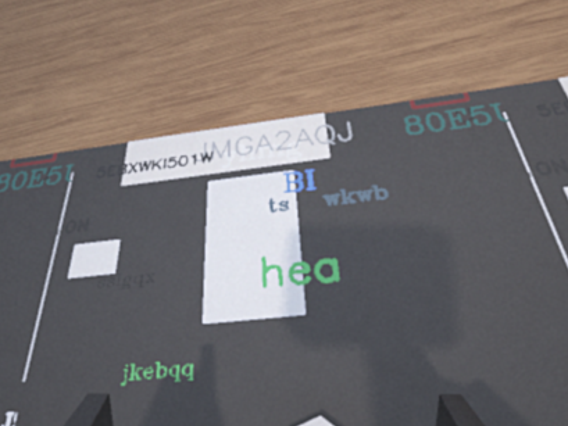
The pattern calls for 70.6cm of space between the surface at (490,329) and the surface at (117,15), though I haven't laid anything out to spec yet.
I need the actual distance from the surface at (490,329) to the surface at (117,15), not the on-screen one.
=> 43.1cm.
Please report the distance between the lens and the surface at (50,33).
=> 43.2cm.
